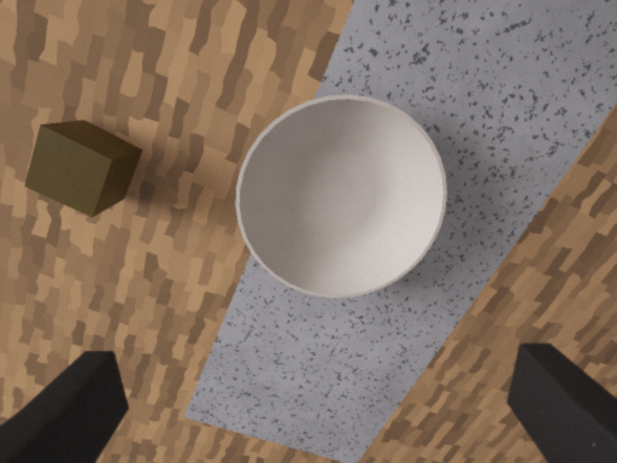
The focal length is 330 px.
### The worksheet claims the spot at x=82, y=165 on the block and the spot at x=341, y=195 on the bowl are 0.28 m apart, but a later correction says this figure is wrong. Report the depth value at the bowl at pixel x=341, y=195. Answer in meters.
0.304 m or so.

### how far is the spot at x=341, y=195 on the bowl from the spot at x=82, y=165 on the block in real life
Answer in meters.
That's roughly 0.205 m.

